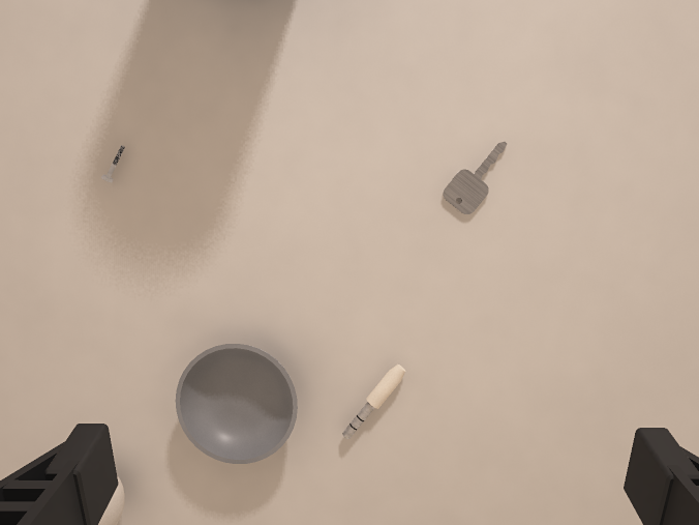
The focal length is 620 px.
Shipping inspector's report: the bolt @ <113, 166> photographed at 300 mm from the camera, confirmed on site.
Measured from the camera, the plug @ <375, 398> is 297 mm away.
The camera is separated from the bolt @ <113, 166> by 300 mm.
